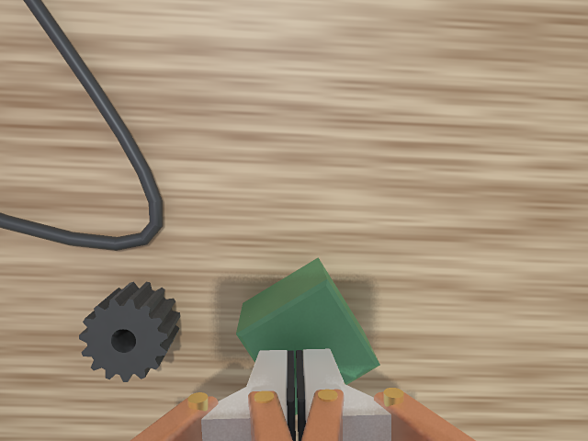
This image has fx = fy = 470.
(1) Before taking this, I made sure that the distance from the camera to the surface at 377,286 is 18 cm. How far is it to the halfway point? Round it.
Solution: 9 cm.
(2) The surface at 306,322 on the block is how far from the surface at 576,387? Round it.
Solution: Around 12 cm.
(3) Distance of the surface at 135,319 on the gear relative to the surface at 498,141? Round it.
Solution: Around 14 cm.
